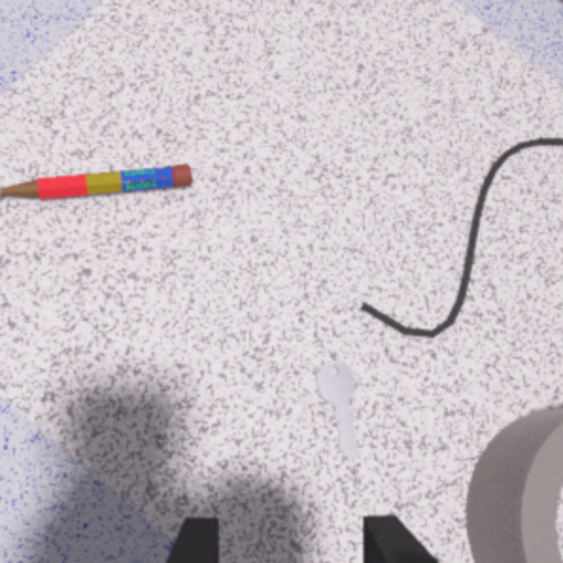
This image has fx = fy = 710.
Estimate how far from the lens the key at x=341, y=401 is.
13.1 inches
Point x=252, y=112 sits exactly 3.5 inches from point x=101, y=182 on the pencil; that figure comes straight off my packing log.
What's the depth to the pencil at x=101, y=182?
12.9 inches
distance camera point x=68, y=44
13.8 inches
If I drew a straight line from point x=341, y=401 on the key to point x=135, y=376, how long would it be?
3.8 inches
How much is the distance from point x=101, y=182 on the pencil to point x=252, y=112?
3.5 inches
